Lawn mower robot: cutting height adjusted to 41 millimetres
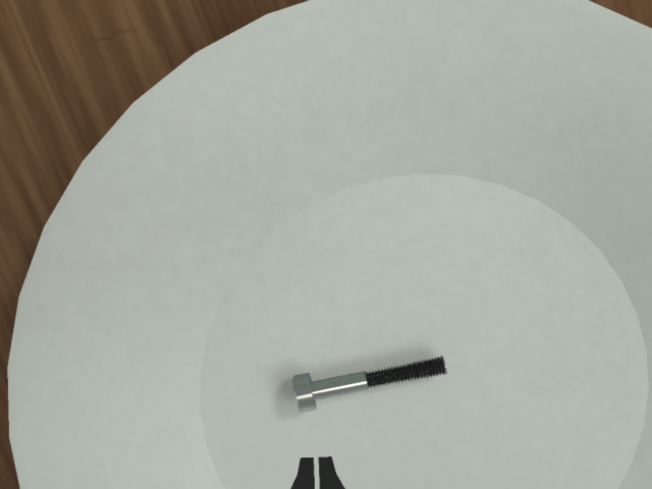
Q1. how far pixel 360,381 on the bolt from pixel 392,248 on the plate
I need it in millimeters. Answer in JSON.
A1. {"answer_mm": 34}

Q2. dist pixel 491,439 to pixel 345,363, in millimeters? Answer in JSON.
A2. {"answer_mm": 44}

